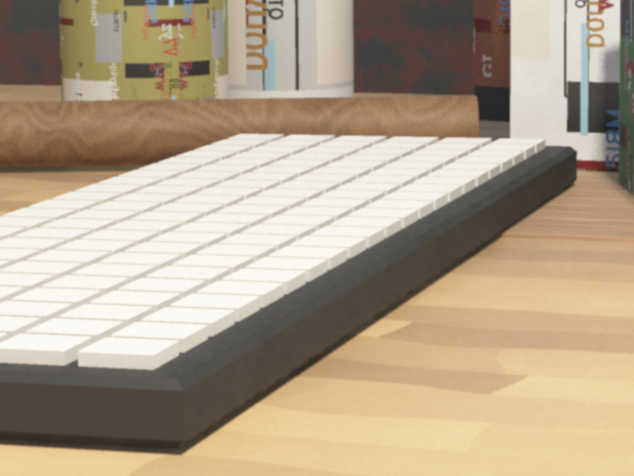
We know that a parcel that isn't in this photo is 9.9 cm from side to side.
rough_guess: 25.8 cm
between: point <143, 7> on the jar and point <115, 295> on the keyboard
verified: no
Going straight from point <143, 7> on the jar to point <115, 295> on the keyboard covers 46.6 cm.
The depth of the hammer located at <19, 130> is 98 cm.
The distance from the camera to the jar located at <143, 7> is 104.8 cm.
